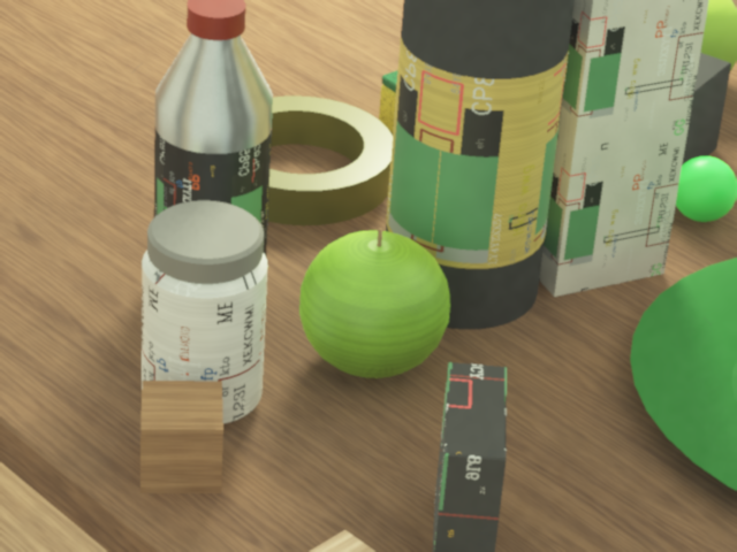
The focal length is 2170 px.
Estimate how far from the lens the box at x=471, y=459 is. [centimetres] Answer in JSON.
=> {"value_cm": 96.2}
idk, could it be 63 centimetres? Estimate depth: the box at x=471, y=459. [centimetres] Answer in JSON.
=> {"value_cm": 96.2}
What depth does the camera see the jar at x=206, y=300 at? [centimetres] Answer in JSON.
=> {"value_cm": 104.7}
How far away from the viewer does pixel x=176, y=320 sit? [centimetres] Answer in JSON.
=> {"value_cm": 105.6}
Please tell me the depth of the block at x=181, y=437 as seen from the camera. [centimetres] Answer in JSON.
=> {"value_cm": 103.4}
